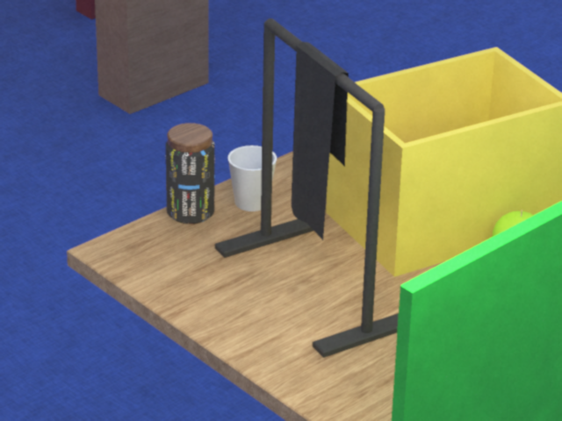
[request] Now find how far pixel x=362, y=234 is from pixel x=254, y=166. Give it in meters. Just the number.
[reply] 0.22
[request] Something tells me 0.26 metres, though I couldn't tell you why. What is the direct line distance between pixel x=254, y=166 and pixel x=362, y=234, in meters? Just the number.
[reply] 0.22
